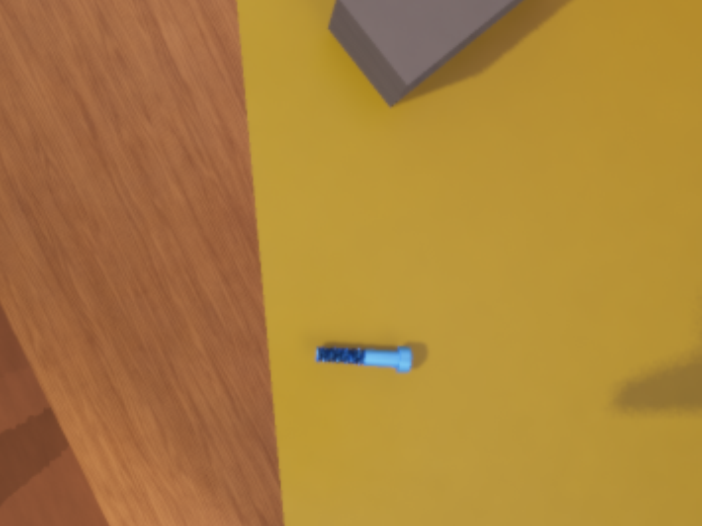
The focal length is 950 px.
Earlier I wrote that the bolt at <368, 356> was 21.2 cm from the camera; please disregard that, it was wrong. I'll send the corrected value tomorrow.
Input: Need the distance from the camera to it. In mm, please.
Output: roughly 275 mm
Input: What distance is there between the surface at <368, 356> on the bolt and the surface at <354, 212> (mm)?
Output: roughly 43 mm
